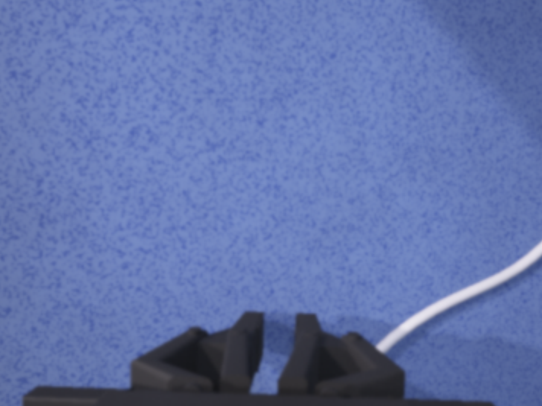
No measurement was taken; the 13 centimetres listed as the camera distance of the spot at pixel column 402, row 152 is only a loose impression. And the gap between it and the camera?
It's 15.2 centimetres away.
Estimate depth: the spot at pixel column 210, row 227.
It's about 14.2 centimetres away.
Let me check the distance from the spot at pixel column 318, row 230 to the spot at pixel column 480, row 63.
The distance is about 11.1 centimetres.
